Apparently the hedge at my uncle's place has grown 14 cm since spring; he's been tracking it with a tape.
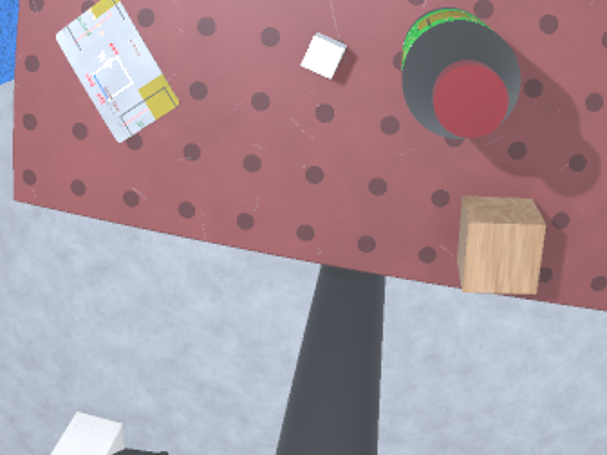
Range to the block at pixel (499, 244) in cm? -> 37.8 cm
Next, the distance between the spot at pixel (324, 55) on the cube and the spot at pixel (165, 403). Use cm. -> 148.8 cm
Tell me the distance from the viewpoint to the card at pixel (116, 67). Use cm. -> 41.6 cm
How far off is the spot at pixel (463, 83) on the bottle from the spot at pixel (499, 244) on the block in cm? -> 15.4 cm
